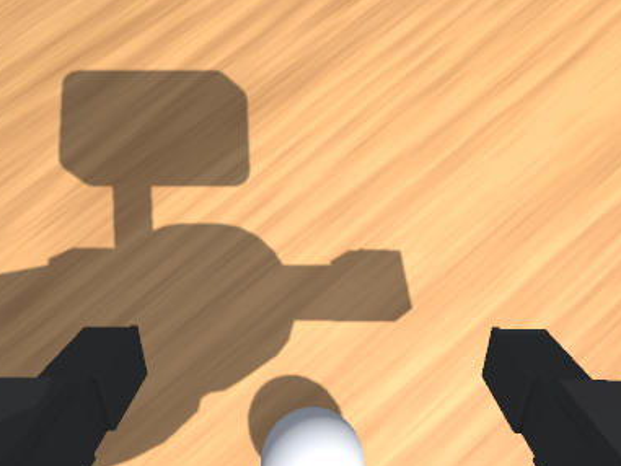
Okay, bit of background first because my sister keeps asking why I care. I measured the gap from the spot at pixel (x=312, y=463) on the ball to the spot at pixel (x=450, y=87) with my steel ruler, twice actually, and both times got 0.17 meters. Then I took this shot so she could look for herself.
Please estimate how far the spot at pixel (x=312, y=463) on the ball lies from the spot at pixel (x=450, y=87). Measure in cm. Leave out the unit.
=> 17
